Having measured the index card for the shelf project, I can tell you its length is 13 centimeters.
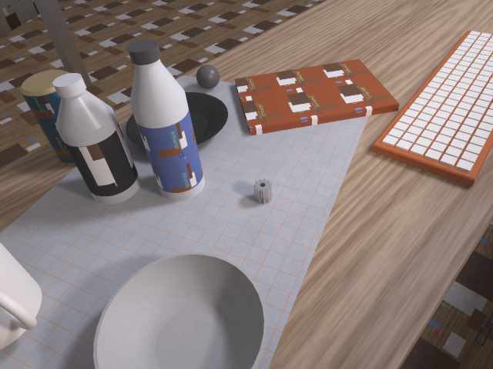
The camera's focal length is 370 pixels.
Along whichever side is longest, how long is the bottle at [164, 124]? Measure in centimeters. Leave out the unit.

19.5

